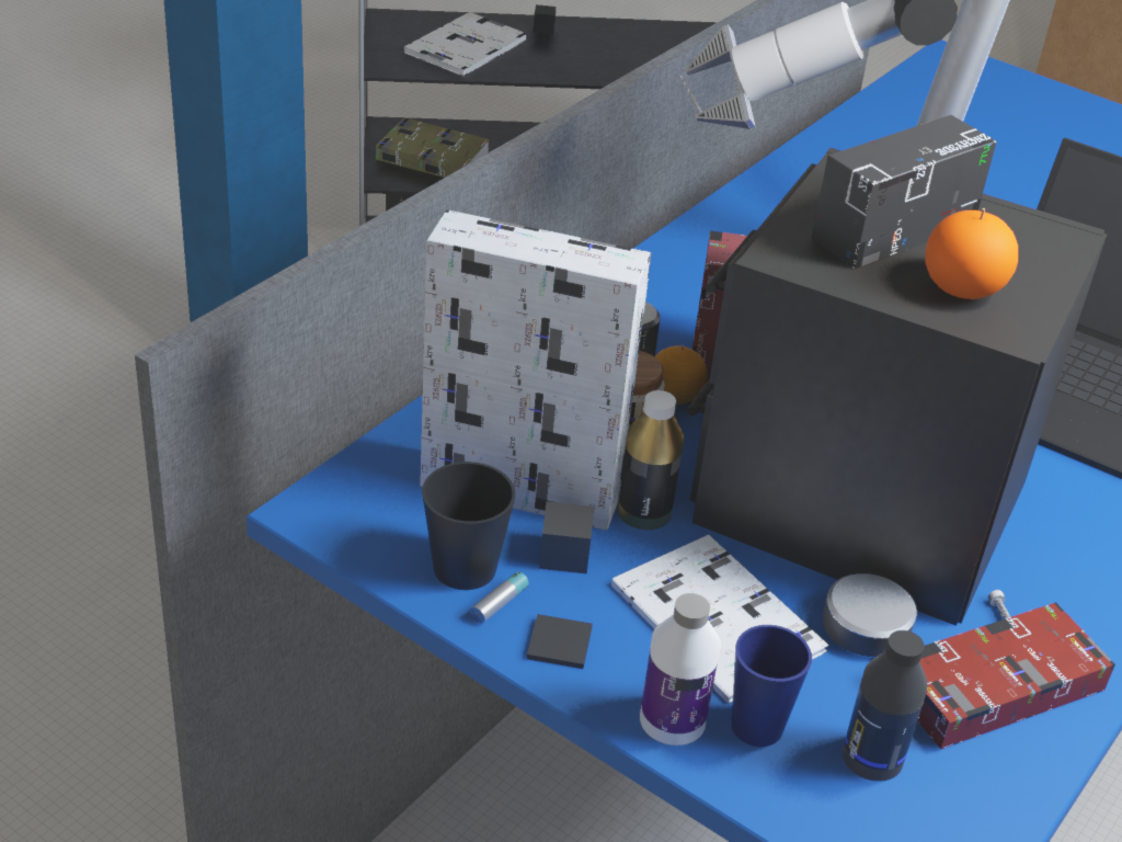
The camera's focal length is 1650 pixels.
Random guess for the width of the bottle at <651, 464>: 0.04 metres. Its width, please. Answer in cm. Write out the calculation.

Depth ~ 162.2 cm
Edge pixels: (625, 456), (679, 463)
Size in pixels = sqrt((679 - 625)**2 + (463 - 456)**2) = 54 px
Physical size = depth * size in pixels / focal length = 162.2 * 54 / 1650 = 5.3 cm
